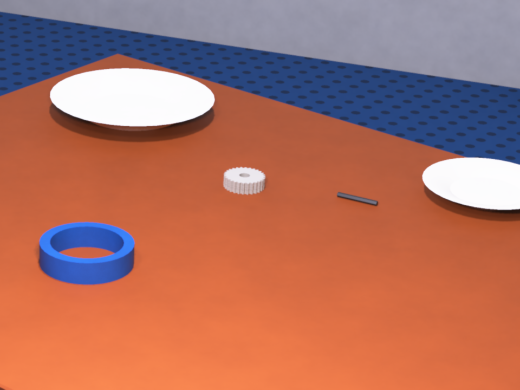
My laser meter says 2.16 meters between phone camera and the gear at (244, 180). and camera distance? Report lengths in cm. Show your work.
Distance from the camera = 216.0 cm (given)
Answer: 216.0 cm
